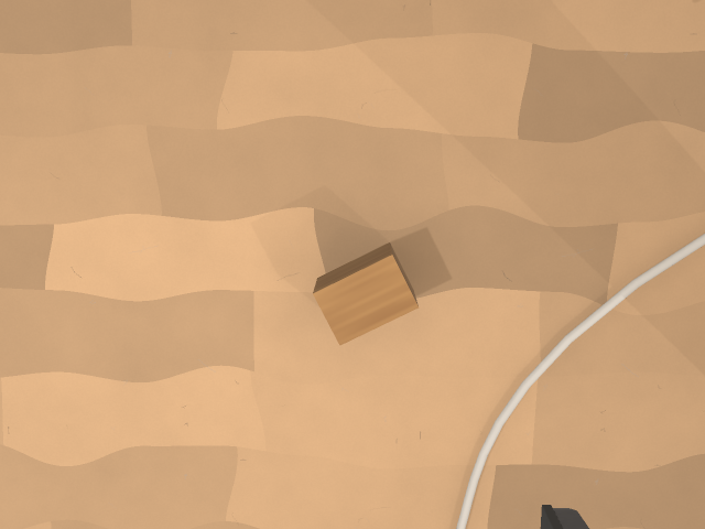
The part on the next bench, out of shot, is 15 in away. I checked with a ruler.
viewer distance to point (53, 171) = 13.8 in.
